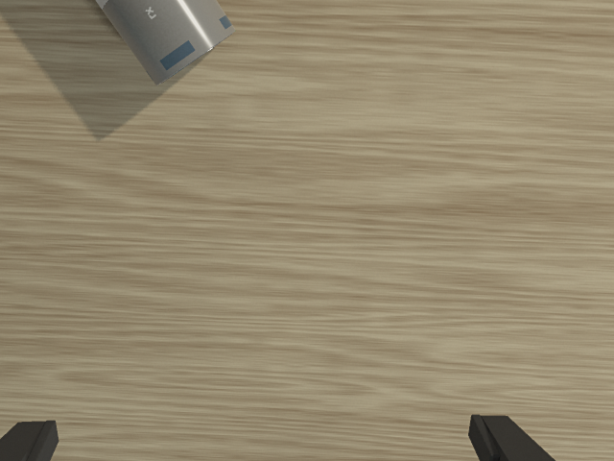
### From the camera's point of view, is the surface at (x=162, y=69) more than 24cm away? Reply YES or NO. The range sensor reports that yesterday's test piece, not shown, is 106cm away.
NO.

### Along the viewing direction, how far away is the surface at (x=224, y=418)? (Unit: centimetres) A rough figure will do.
Somewhere near 28cm.

